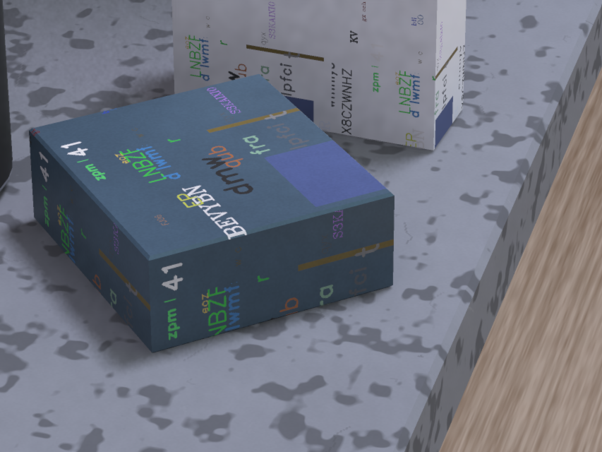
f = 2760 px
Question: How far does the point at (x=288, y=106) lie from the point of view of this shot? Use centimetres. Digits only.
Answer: 76.2

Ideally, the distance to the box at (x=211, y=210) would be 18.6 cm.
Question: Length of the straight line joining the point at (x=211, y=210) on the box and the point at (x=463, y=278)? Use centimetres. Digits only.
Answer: 7.4

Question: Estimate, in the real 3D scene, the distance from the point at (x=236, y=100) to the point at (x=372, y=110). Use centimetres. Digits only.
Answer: 5.2

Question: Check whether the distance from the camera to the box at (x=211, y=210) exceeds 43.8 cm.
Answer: yes

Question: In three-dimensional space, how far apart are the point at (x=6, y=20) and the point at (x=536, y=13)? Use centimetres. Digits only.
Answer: 16.8

